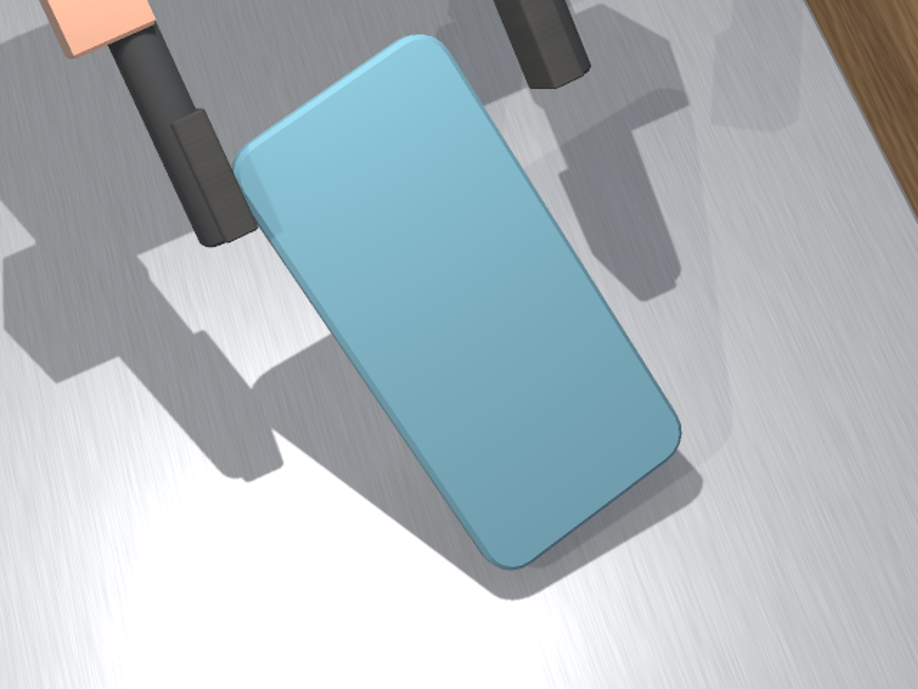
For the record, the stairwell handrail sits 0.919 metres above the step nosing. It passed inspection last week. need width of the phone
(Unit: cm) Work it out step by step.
Distance ≈ 54.0 cm
Edge pixels: (359, 372), (563, 233)
Span in the image = √((563 − 359)² + (372 − 233)²) = 247 px
Focal length ≈ 1870 px
Real span = distance × span in the image ÷ focal length = 54.0 × 247 ÷ 1870 = 7.1 cm
